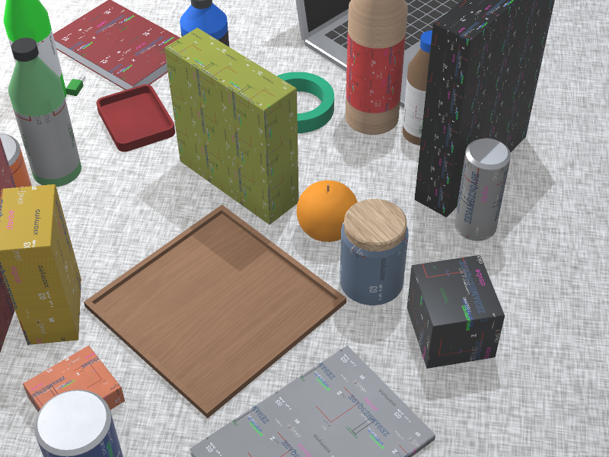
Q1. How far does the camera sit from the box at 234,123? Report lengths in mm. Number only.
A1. 1209

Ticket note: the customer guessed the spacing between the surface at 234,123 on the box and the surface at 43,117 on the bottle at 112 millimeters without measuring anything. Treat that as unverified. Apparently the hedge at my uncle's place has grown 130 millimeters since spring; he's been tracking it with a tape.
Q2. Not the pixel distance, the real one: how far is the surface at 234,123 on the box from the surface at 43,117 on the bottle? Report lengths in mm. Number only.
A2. 246

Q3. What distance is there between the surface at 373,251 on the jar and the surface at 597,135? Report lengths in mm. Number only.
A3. 455

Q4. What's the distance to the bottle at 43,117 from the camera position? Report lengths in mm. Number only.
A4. 1251

